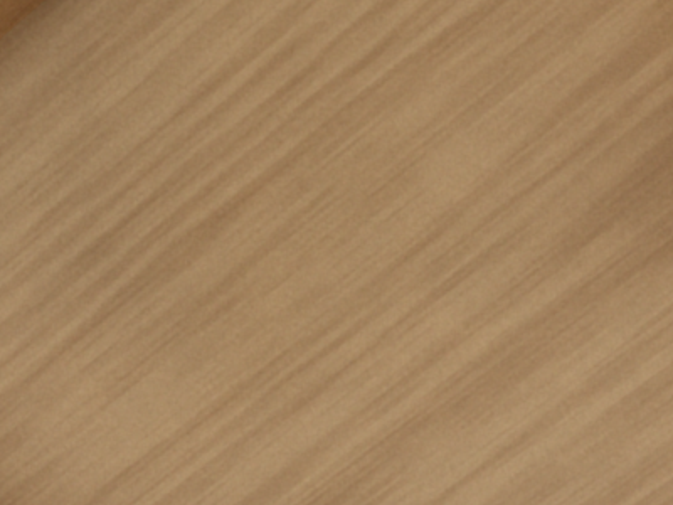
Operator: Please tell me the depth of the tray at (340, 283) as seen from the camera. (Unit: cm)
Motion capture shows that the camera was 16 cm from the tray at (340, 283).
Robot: It's 16 cm away.
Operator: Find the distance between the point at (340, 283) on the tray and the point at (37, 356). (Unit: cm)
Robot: Straight line: 5.5 cm.
